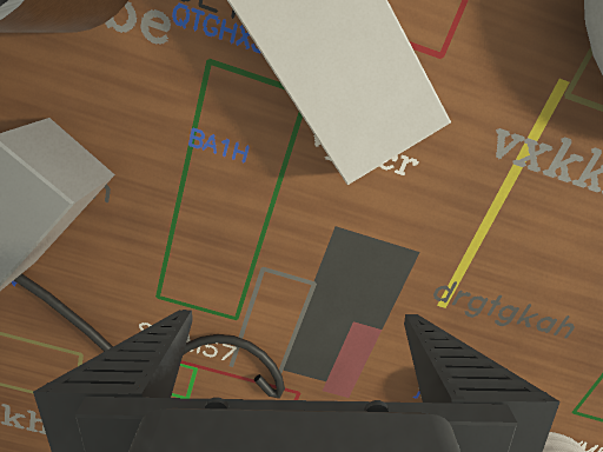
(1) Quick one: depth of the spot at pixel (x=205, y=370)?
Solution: 30.1 cm
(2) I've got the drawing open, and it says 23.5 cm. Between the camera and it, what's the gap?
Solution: 23.5 cm
